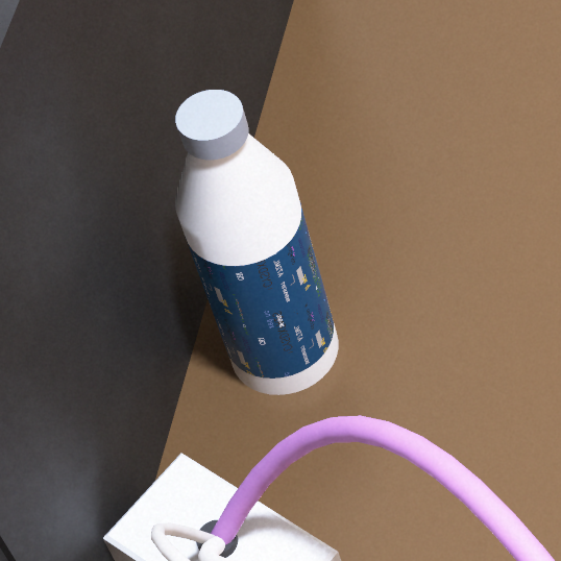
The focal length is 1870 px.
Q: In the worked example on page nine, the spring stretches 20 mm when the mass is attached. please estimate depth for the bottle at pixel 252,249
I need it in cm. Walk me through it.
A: Actual size ≈ 5.5 cm
Opposite edges: (193, 261), (304, 221)
Apparent size = sqrt((304 - 193)^2 + (261 - 221)^2) = 118 px
Distance = focal length * actual size / apparent size = 1870 * 5.5 / 118 = 87.2 cm
